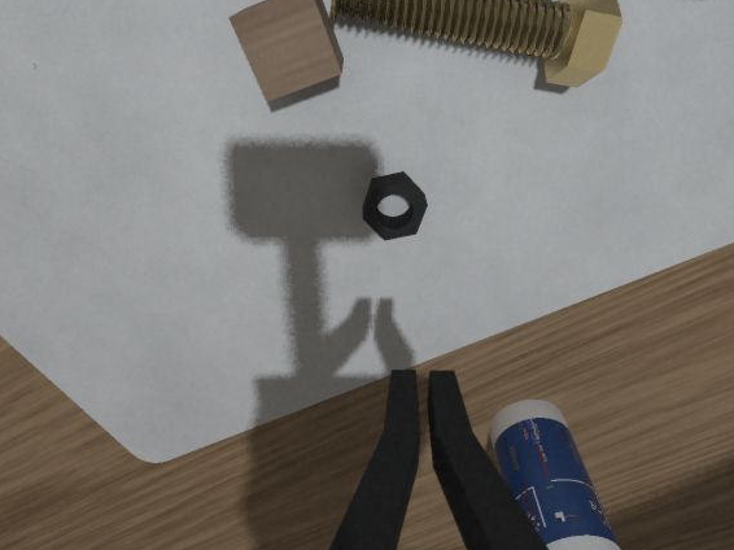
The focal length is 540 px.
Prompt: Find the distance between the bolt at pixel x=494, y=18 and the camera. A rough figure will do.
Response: 19 centimetres

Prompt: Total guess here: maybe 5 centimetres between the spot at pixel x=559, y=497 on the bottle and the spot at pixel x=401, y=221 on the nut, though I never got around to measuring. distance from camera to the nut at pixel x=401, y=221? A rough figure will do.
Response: 25 centimetres

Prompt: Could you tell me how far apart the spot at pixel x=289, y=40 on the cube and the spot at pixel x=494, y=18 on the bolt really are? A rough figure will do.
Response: 7 centimetres

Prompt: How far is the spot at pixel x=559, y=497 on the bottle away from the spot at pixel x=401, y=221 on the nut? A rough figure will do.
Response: 16 centimetres

